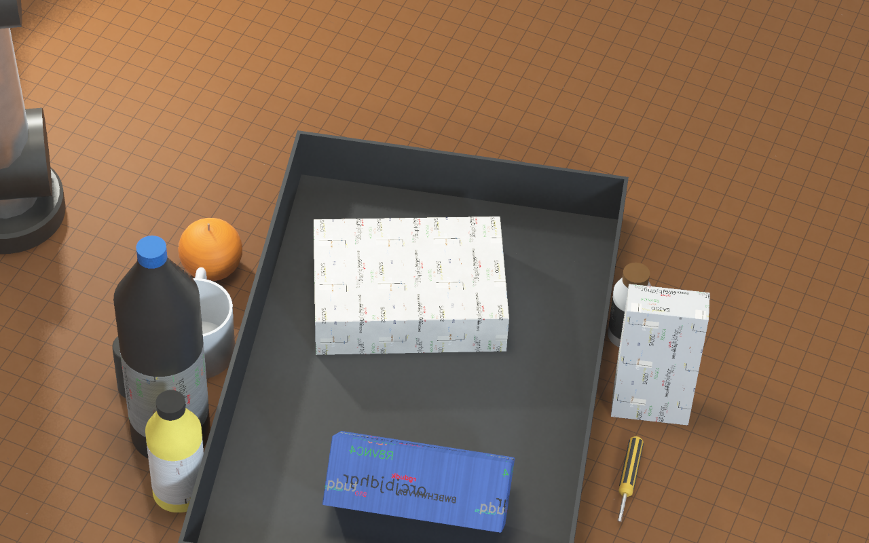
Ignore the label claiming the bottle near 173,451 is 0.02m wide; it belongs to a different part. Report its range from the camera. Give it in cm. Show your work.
Physical span ≈ 5.7 cm
Edge pixels: (148, 453), (202, 448)
Apparent span = sqrt((202 - 148)^2 + (453 - 448)^2) = 54 px
Focal length ≈ 2210 px
Distance = focal length * physical span / apparent span = 2210 * 5.7 / 54 = 233.3 cm
